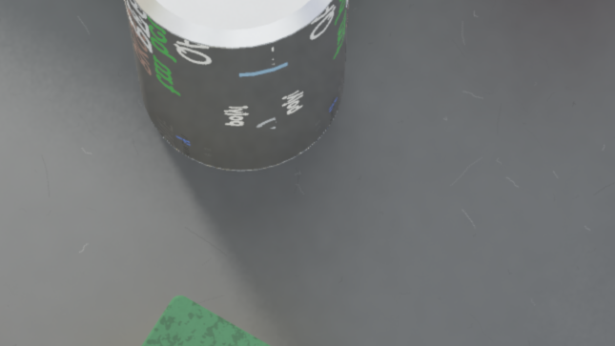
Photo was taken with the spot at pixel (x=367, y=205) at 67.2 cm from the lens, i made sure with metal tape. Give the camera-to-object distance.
67.2 cm
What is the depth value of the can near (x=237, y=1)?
58.4 cm
